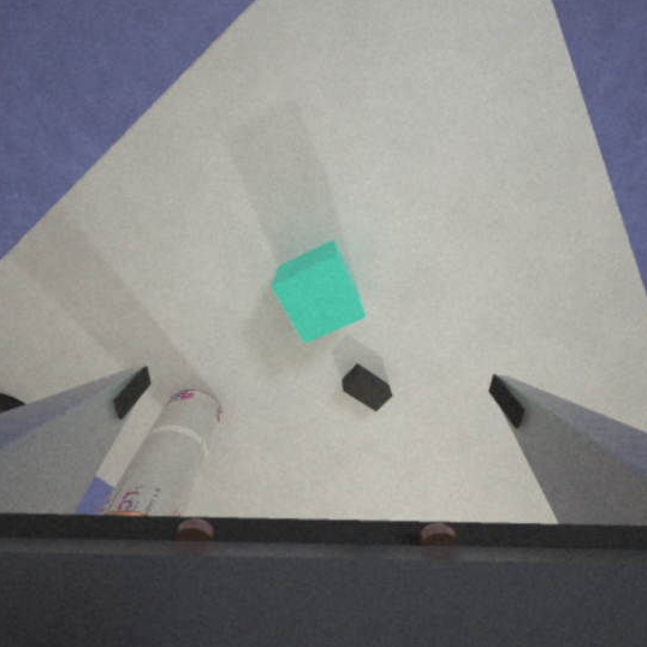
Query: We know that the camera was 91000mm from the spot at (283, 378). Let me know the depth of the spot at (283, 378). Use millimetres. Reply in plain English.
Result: I think there's been a mix-up: it looks like 326mm, not 91000mm.
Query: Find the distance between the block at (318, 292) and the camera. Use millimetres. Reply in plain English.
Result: Its depth is about 236mm.
